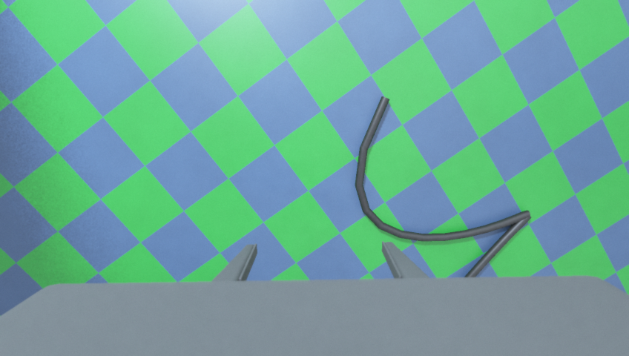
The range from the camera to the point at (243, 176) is 0.237 m.
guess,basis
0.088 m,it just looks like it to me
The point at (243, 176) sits 0.237 m from the camera.
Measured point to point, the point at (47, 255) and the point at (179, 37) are 0.204 m apart.
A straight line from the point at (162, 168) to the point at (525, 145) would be 0.289 m long.
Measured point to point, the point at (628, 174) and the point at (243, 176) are 0.32 m apart.
